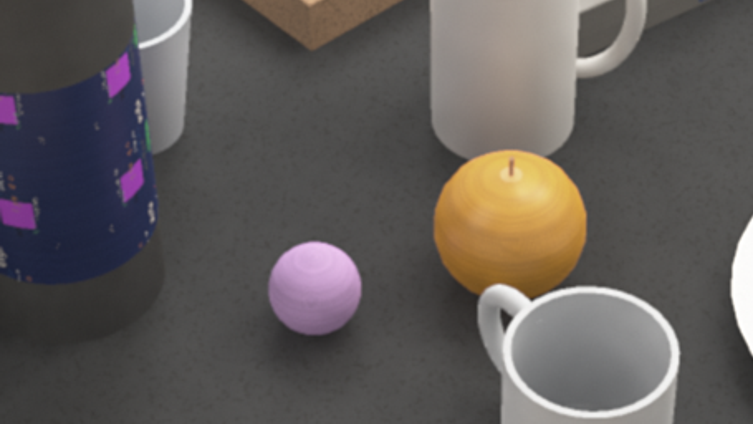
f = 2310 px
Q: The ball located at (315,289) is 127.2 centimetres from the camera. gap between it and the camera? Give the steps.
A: Depth: about 127.2 cm (your figure)
No estimate is needed, so the answer is 127.2 cm.
